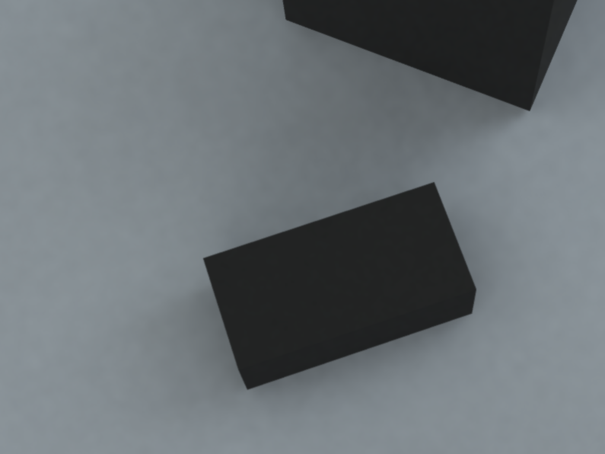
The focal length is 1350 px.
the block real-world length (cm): 7.7
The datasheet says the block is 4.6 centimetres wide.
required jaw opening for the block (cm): 4.6
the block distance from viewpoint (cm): 43.7
